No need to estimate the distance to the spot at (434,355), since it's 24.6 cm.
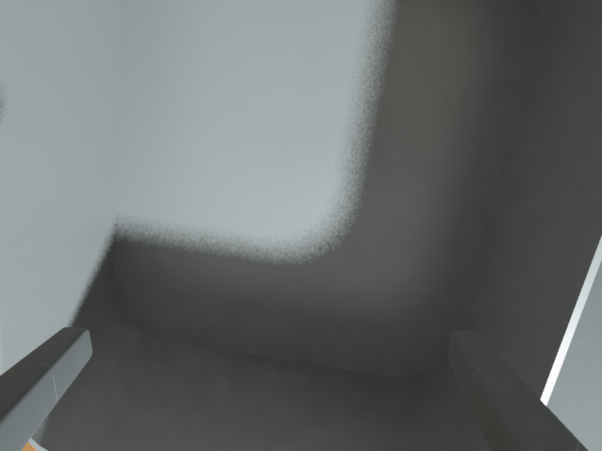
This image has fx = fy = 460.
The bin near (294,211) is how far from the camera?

22.7 cm.

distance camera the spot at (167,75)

21.1 cm.

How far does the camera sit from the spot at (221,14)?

20.2 cm.

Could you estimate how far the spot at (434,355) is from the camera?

24.6 cm.

